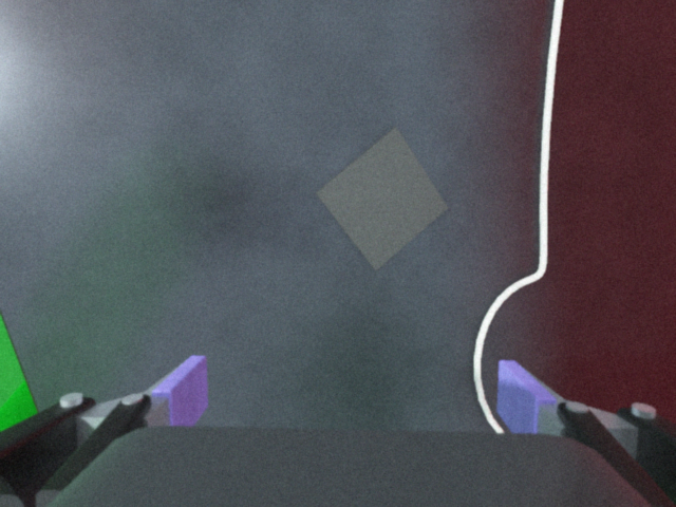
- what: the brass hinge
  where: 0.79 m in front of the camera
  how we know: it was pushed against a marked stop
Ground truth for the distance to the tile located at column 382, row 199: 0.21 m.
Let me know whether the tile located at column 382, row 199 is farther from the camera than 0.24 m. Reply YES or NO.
NO
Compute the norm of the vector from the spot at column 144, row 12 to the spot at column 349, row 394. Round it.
Straight line: 0.21 m.
